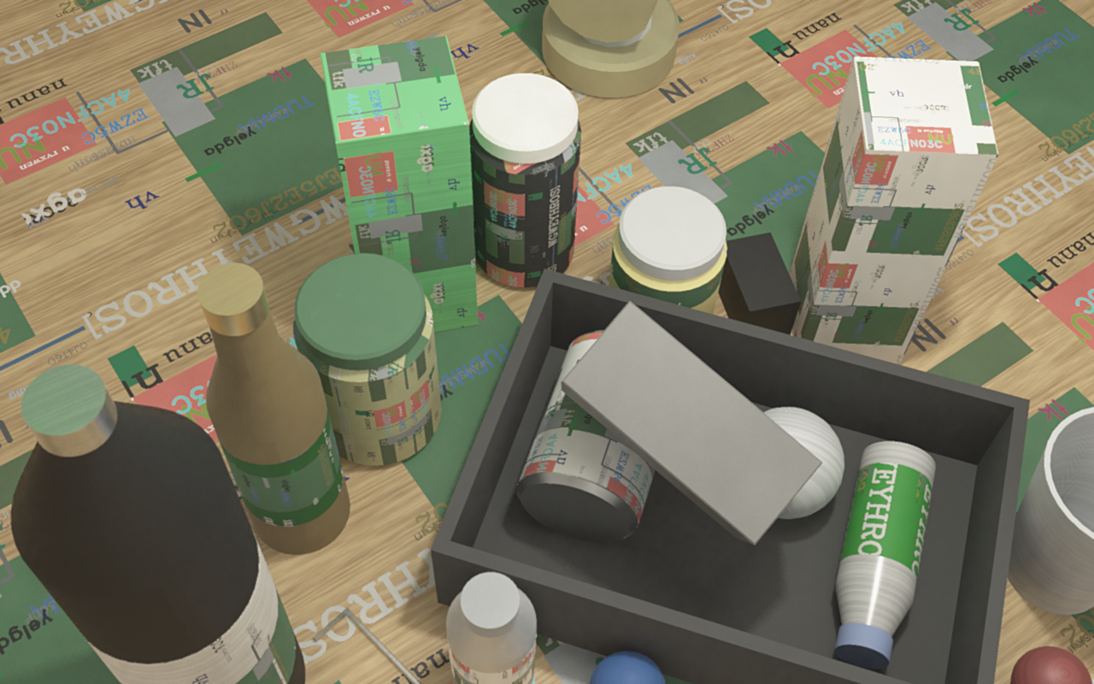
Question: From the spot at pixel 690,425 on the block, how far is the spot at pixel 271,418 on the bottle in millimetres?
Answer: approx 214 millimeters

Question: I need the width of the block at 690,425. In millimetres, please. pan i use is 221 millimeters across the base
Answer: 59 millimeters or so.

